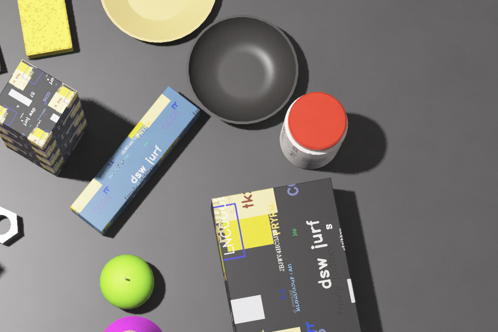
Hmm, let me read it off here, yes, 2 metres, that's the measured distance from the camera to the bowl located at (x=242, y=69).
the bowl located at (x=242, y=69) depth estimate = 2 metres.
